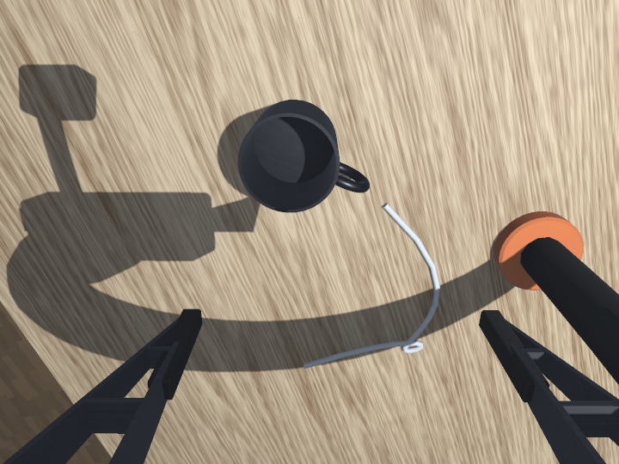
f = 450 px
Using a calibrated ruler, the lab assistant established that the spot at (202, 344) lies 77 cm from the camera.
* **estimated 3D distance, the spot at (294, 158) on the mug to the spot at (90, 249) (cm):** 36
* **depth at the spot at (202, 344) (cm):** 77
